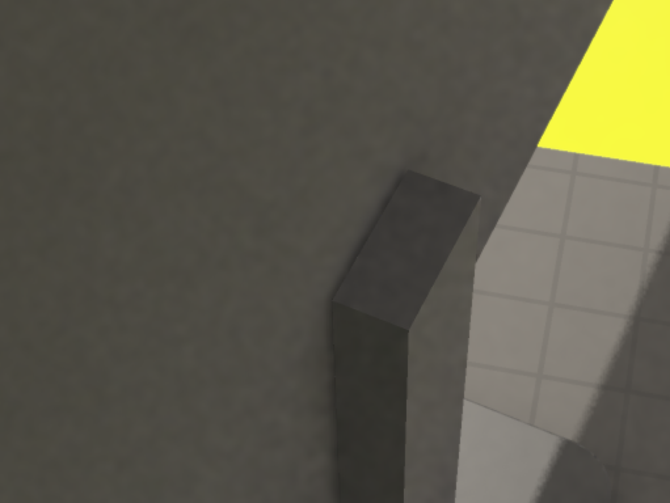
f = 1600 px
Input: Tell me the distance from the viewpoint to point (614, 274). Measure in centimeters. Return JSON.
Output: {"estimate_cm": 81.9}
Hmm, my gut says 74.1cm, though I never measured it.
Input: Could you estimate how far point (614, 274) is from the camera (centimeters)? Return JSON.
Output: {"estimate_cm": 81.9}
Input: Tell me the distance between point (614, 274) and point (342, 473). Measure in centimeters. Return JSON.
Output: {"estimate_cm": 29.8}
